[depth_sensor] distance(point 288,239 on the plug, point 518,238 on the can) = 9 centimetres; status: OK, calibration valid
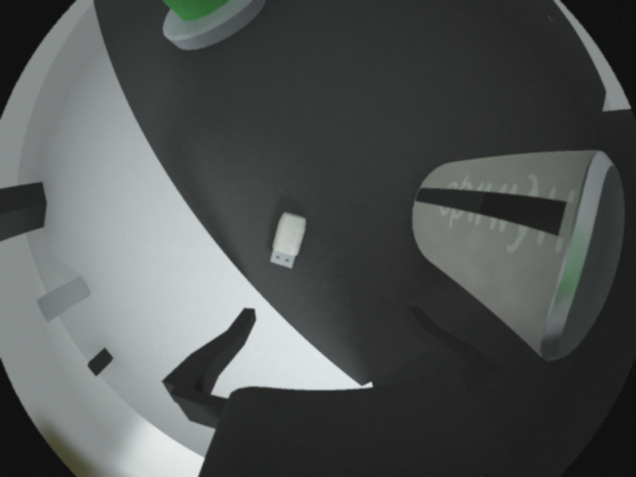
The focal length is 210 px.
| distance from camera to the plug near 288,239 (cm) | 10 |
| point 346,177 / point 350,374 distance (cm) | 13 |
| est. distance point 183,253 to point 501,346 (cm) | 94 |
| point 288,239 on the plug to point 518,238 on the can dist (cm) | 9 |
